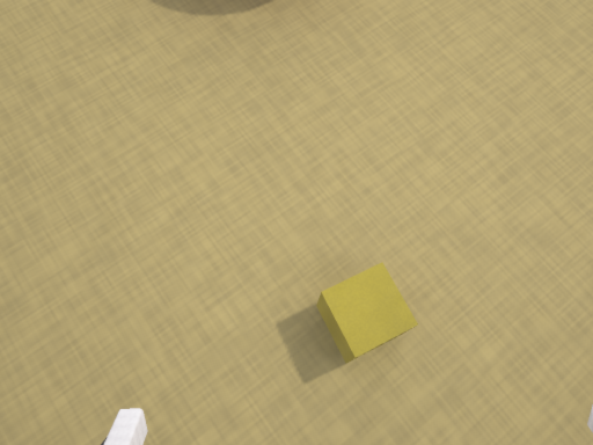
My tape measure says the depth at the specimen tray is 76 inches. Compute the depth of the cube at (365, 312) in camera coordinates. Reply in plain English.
The cube at (365, 312) sits about 6.9 inches away.
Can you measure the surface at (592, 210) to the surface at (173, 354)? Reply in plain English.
~7.5 inches
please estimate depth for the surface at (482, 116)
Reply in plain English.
I'd say 9.3 inches.
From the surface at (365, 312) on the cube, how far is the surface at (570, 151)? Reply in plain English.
My estimate is 5.3 inches.
